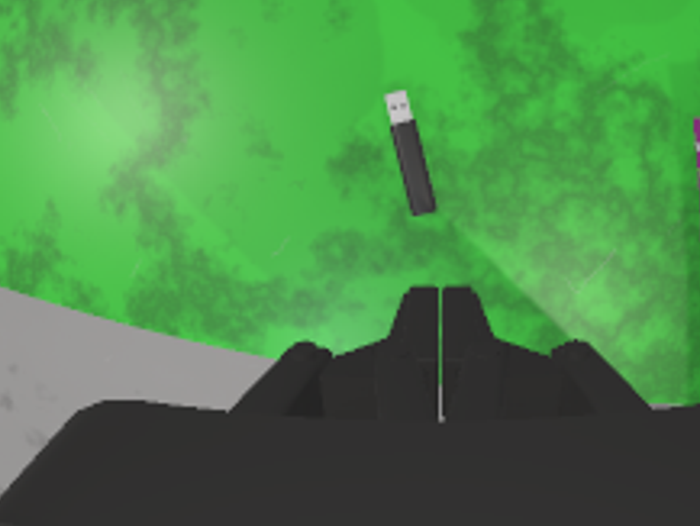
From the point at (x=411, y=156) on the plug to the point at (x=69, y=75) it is 16 cm.
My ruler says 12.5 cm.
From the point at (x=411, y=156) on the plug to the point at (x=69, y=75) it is 12.5 cm.
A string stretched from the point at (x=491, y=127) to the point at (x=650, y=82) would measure 5.5 cm.
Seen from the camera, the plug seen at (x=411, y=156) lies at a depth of 16.8 cm.
